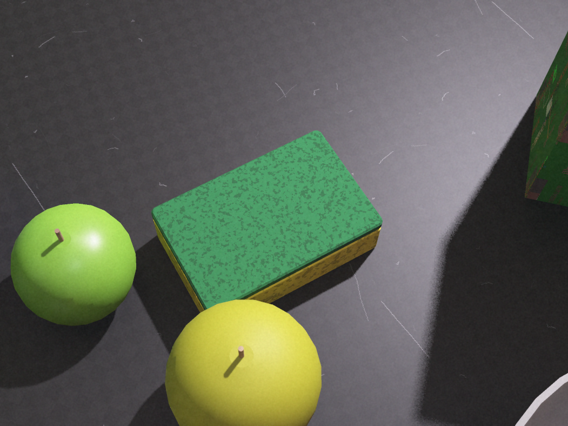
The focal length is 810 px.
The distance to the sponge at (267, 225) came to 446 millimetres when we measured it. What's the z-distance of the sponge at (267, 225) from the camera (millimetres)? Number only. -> 446
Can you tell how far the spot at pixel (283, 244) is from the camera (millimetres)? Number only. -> 441
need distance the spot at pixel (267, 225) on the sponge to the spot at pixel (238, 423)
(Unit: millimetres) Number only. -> 119
